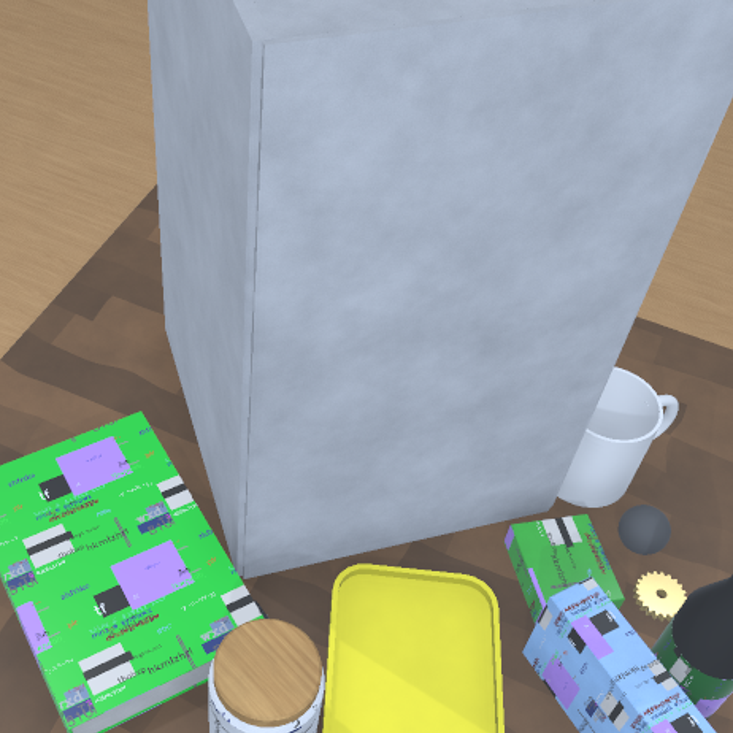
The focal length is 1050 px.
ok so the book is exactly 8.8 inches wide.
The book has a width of 8.8 inches.
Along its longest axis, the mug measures 6.1 inches.
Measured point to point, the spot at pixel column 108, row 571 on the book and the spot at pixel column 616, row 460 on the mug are 22.6 inches apart.
